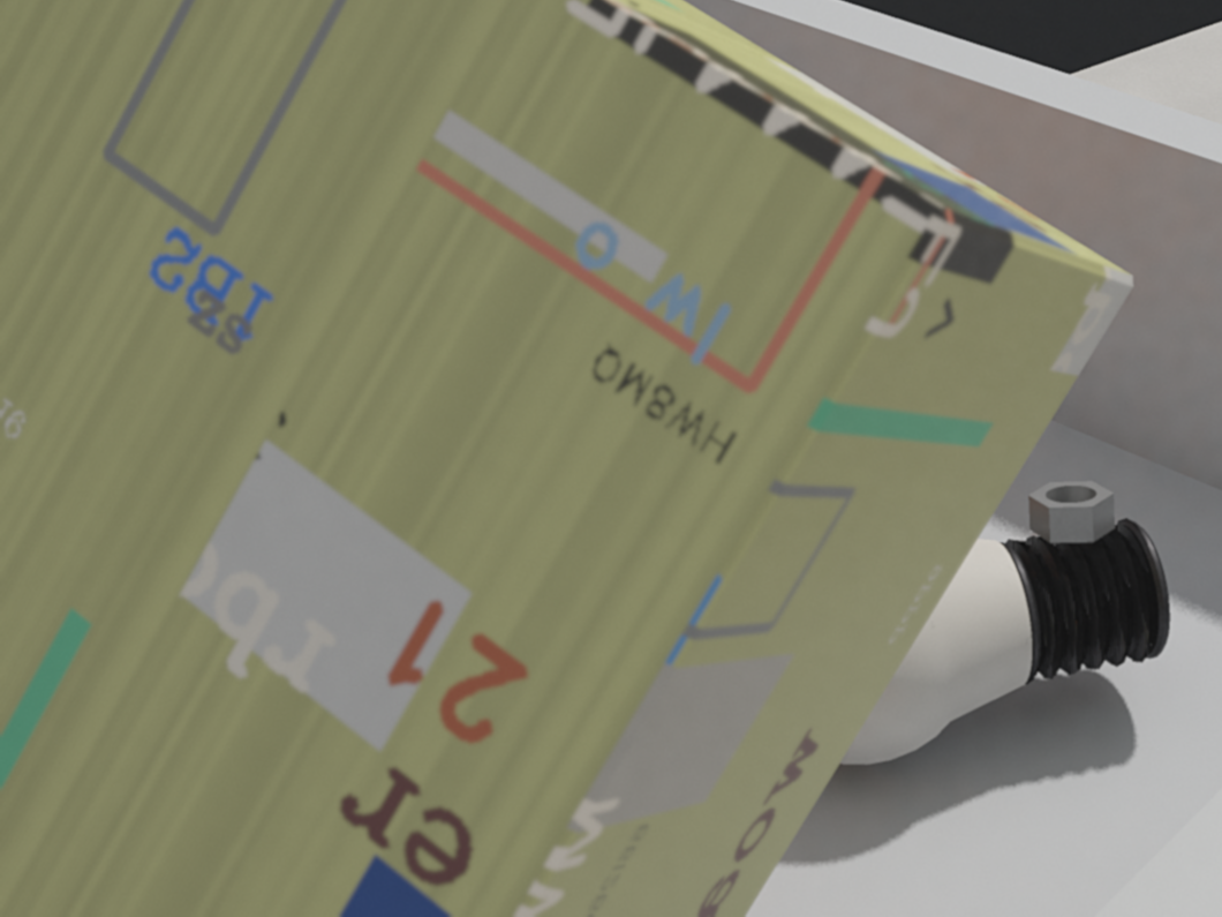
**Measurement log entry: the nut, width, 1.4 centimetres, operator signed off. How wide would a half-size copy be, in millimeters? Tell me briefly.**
It works out to 7 millimeters.

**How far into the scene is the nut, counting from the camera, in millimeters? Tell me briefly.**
The camera is 436 millimeters from the nut.

